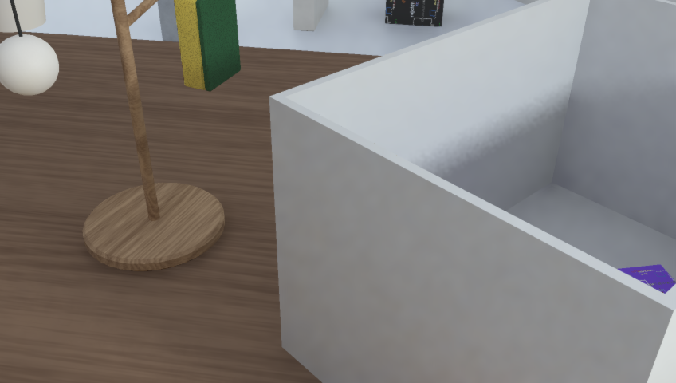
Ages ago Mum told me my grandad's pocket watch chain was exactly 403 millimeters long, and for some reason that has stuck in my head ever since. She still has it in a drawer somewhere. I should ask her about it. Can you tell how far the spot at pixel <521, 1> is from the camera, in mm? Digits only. 3859
